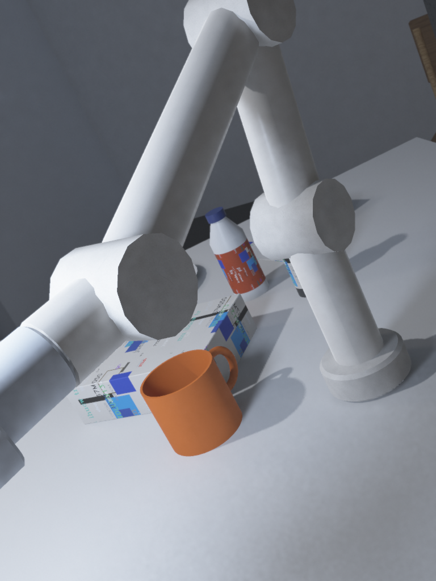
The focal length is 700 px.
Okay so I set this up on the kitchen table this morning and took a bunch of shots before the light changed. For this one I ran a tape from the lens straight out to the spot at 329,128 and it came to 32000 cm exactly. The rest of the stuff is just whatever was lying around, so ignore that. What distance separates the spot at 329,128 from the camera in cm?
About 410.3 cm, going by the photo. Is 32000 cm a typo?
